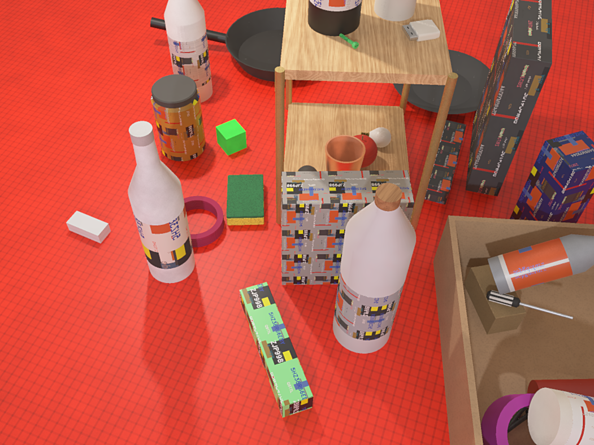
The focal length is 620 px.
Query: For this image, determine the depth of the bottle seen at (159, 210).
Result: 86 cm
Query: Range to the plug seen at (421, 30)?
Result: 88 cm
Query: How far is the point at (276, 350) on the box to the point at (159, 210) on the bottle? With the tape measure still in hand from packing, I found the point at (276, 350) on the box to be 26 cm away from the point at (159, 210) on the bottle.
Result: 26 cm
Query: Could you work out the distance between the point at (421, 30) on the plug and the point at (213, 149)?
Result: 48 cm
